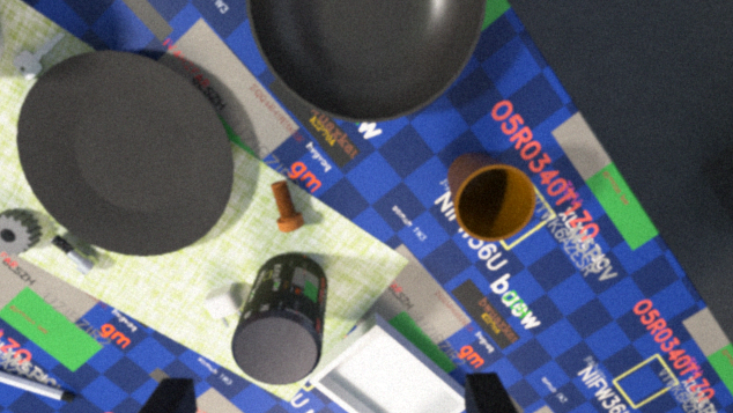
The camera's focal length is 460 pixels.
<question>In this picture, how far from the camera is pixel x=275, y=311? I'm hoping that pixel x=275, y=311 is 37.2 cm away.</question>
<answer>The distance from the camera to pixel x=275, y=311 is 36.5 cm.</answer>
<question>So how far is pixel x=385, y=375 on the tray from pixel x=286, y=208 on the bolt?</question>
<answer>The direct distance between pixel x=385, y=375 on the tray and pixel x=286, y=208 on the bolt works out to 22.8 cm.</answer>
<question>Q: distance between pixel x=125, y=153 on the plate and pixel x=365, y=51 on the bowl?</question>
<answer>From pixel x=125, y=153 on the plate to pixel x=365, y=51 on the bowl it is 23.5 cm.</answer>
